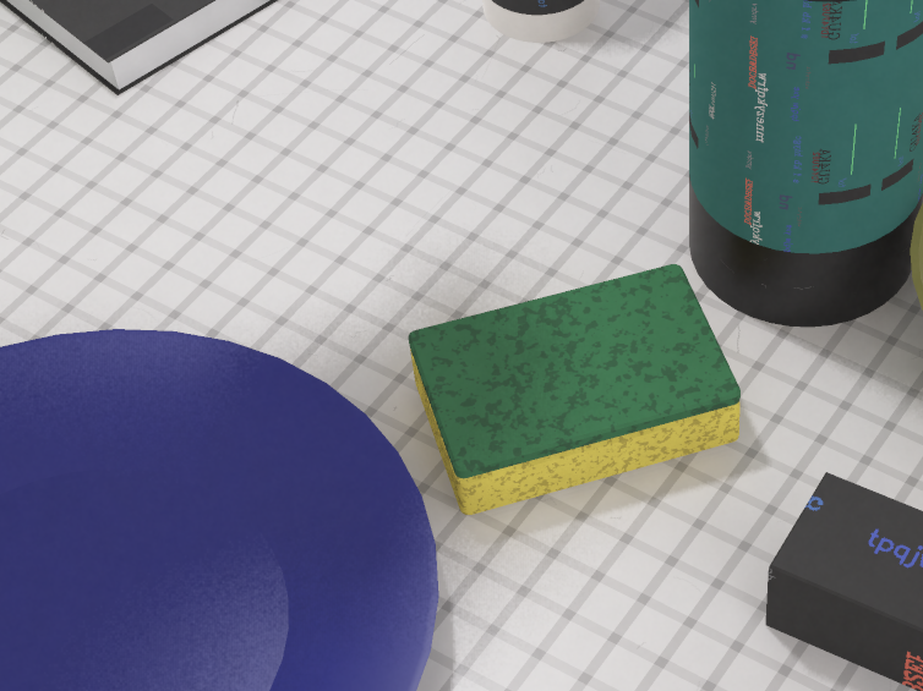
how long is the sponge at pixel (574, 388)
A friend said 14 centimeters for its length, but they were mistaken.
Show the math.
Distance ≈ 71.9 cm
Edge pixels: (431, 425), (719, 346)
Span in pixels = √((719 - 431)² + (425 - 346)²) = 299 px
Focal length ≈ 2060 px
Physical span = distance · span in pixels / focal length = 71.9 · 299 / 2060 = 10.4 cm
